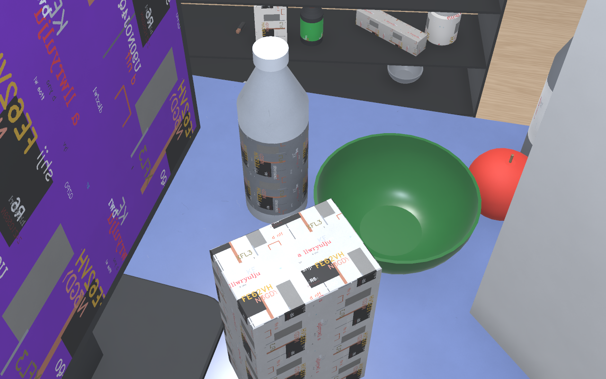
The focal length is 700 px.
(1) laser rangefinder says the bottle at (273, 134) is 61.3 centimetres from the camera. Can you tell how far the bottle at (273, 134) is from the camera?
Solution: It's 61.3 centimetres away.
